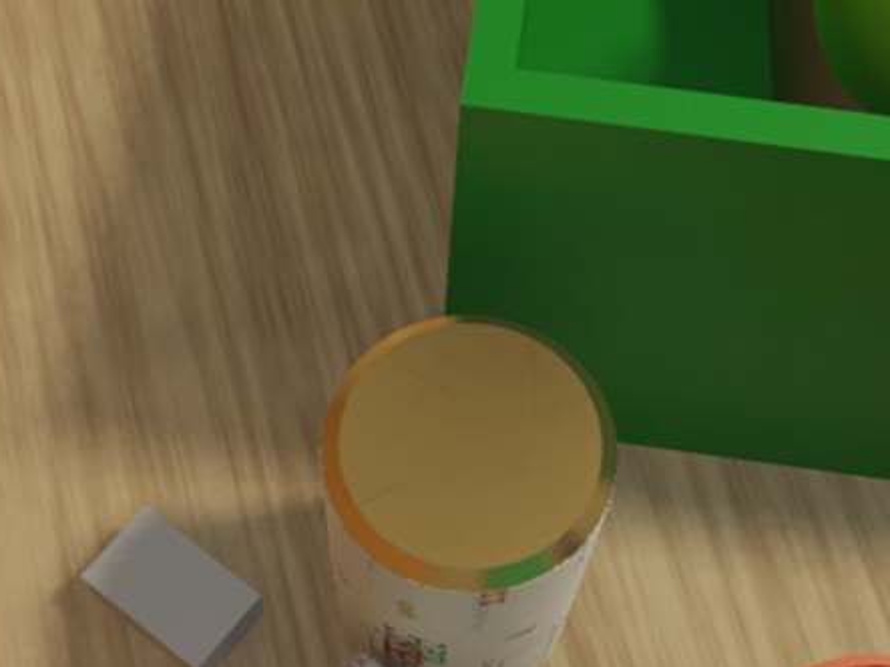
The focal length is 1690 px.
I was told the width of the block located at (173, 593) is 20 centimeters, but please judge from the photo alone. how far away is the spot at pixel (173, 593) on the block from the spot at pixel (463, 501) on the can 12.9 centimeters
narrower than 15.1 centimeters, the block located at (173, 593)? yes
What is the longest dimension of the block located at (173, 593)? 4.4 centimeters
